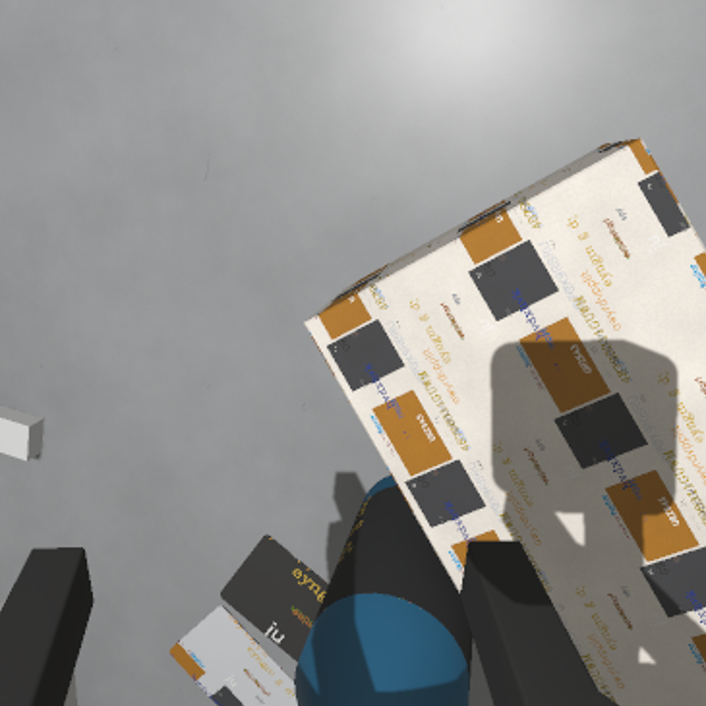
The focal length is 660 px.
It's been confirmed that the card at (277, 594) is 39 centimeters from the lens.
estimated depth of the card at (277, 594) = 39 centimeters
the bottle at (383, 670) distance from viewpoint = 23 centimeters
